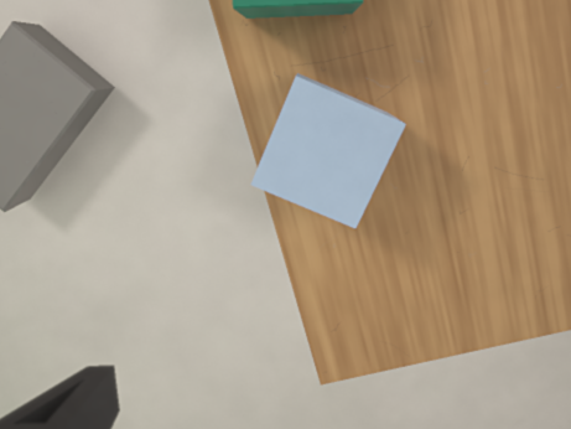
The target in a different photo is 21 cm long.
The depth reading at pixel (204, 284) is 29.3 cm.
